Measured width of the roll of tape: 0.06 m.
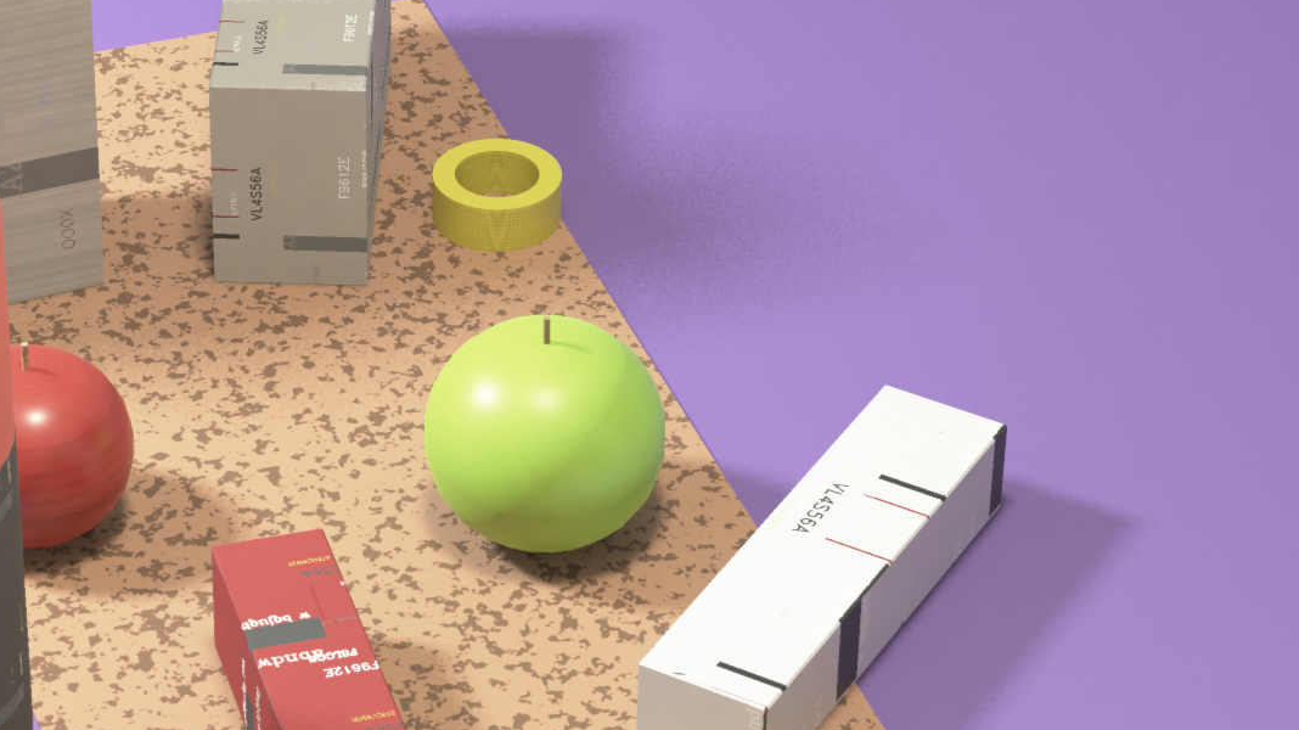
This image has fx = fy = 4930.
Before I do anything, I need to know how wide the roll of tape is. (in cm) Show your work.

True span = 6.0 cm, as given
There's nothing to calculate: the width is 6.0 cm.
